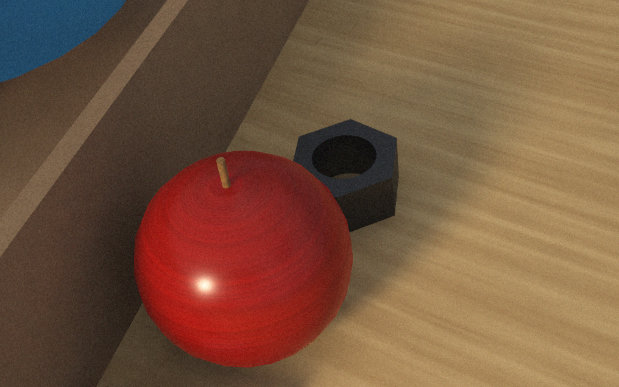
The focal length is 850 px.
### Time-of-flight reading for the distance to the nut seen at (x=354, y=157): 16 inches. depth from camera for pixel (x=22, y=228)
11.1 inches.

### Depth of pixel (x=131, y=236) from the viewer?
13.9 inches.

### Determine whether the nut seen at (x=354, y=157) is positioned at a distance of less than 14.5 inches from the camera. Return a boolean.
False

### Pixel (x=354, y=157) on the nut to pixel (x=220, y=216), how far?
4.9 inches.

